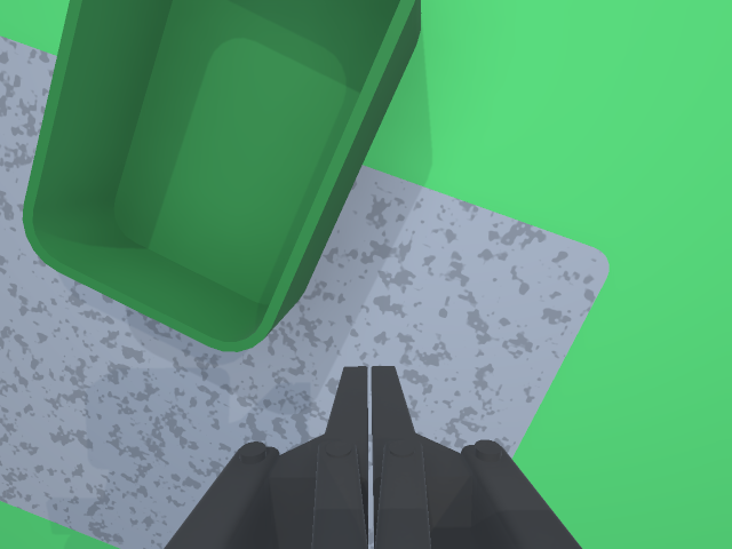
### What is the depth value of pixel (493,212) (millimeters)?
The camera sees pixel (493,212) at a depth of 179 millimetres.

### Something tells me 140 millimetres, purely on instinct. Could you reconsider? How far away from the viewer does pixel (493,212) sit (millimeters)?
The camera is separated from pixel (493,212) by 179 millimetres.

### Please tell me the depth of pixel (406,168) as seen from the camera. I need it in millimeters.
The camera is separated from pixel (406,168) by 180 millimetres.

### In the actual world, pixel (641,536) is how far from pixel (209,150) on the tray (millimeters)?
The direct distance between pixel (209,150) on the tray and pixel (641,536) works out to 269 millimetres.

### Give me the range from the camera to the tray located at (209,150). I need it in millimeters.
The depth of the tray located at (209,150) is 185 millimetres.

